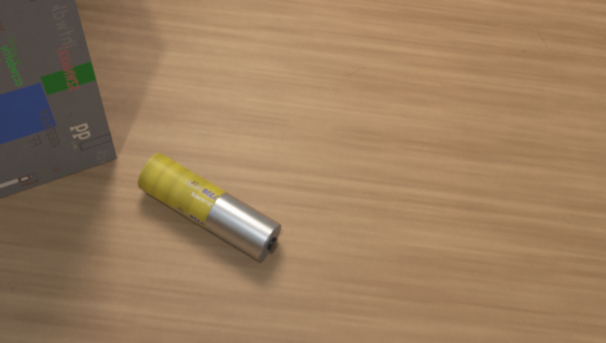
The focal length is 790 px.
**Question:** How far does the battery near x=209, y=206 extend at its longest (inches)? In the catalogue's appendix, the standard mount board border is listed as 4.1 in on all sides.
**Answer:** 2 in

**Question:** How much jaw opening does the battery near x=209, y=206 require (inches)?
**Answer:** 0.5 in

